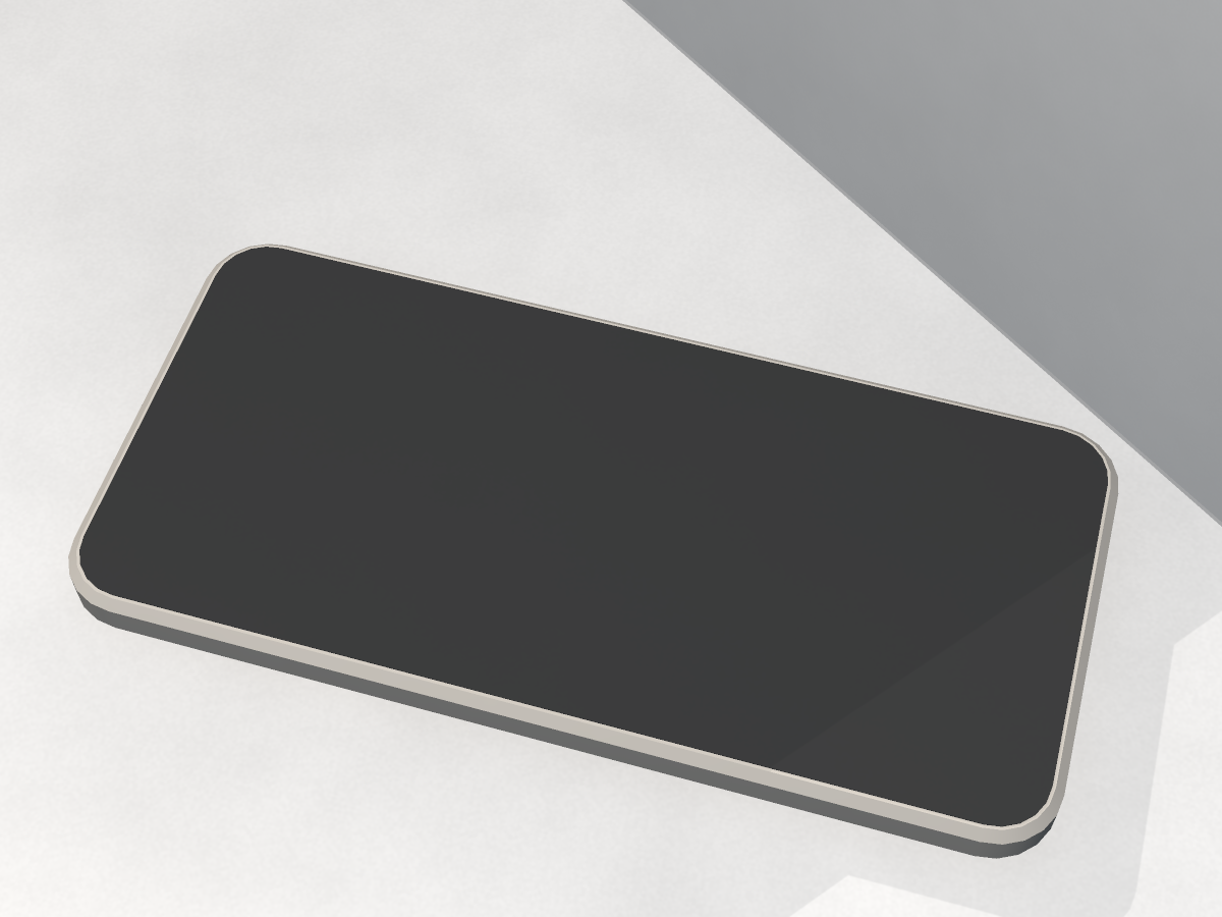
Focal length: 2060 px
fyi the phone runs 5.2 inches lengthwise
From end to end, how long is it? 5.2 inches
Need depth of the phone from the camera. Approx. 10.7 inches
